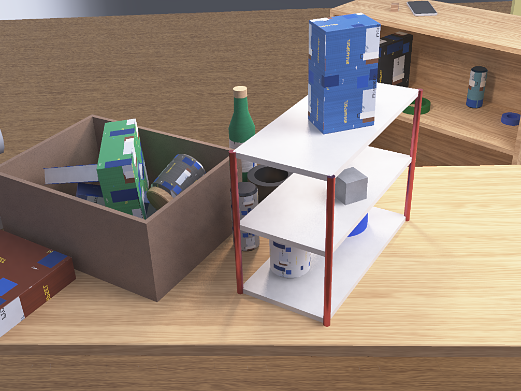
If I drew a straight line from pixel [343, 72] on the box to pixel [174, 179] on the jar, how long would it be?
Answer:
I'd say 0.4 m.
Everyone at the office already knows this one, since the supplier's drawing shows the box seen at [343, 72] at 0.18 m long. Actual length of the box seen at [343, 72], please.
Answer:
0.18 m.
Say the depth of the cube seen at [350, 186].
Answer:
The depth is 1.138 m.
